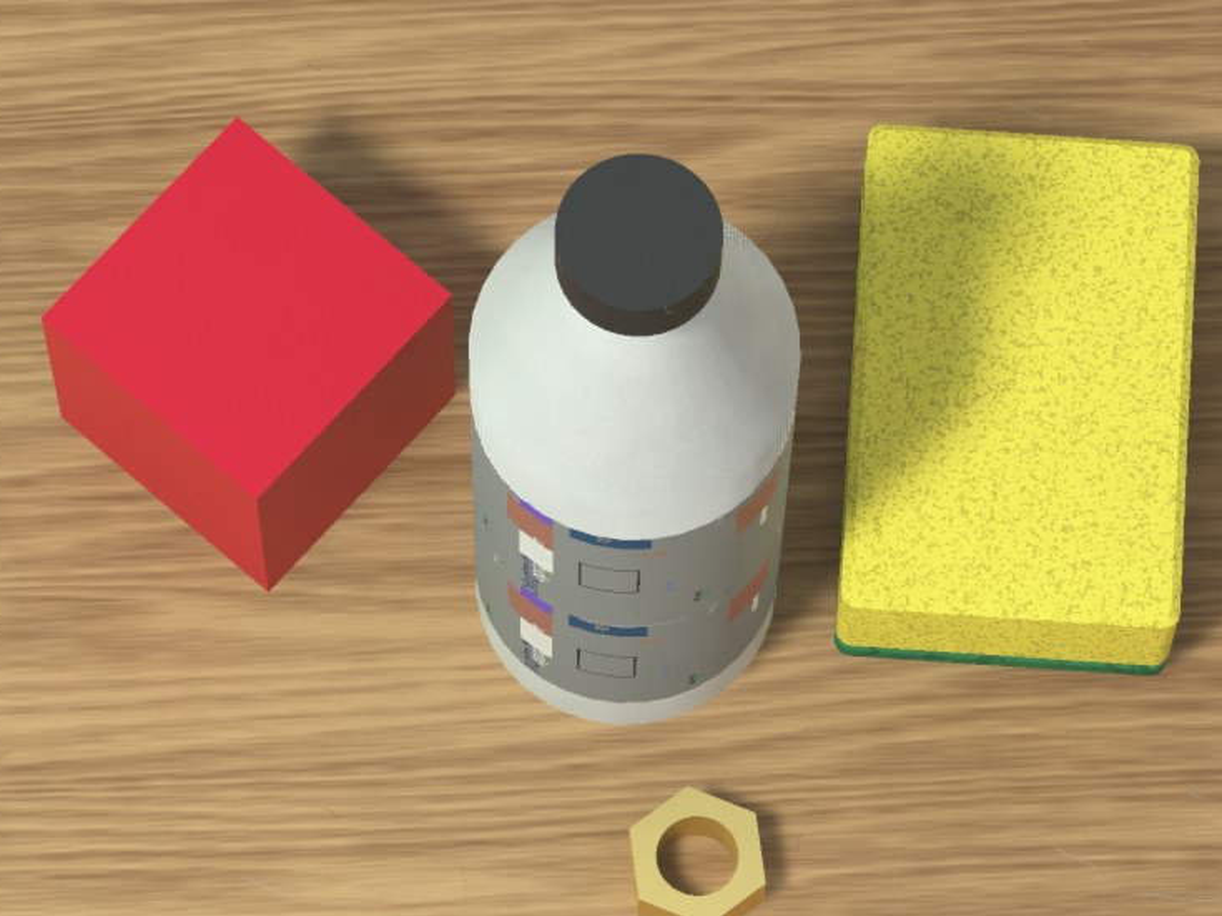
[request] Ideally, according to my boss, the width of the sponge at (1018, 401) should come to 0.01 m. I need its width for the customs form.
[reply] 0.07 m
